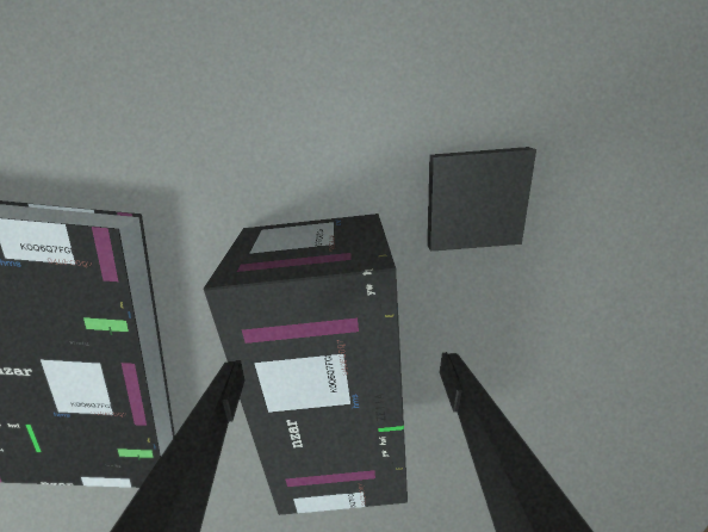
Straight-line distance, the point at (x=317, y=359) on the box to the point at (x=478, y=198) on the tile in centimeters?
Approx. 13 centimeters.
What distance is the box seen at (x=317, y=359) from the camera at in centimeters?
Approx. 17.4 centimeters.
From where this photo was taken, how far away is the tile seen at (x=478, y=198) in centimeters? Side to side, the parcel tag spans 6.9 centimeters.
Approx. 21 centimeters.
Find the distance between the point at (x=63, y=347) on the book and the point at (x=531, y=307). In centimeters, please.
Approx. 31.4 centimeters.
